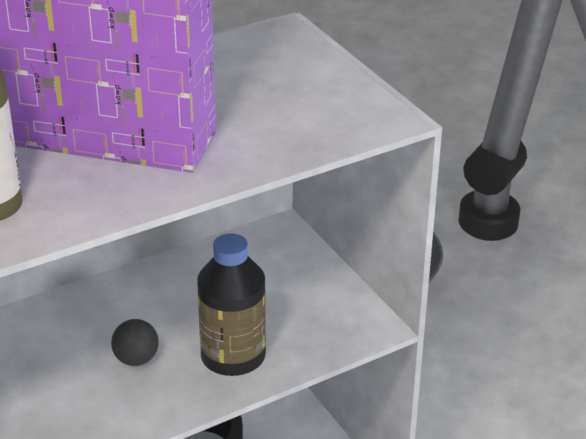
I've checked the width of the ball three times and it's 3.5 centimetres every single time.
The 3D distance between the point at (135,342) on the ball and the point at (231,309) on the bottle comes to 8.2 centimetres.
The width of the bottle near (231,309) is 4.9 centimetres.
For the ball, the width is 3.5 centimetres.
